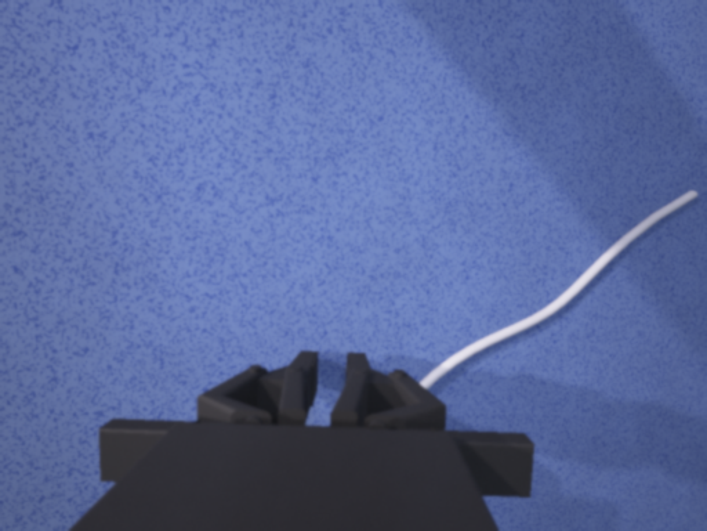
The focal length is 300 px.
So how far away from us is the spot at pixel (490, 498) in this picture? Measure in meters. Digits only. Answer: 0.195
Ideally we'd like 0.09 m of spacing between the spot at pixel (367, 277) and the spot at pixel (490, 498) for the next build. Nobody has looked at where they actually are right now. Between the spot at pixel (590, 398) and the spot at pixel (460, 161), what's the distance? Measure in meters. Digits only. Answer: 0.185
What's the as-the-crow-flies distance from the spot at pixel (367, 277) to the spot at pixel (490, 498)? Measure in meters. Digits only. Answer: 0.171
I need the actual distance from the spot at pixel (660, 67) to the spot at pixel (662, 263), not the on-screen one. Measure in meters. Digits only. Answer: 0.12
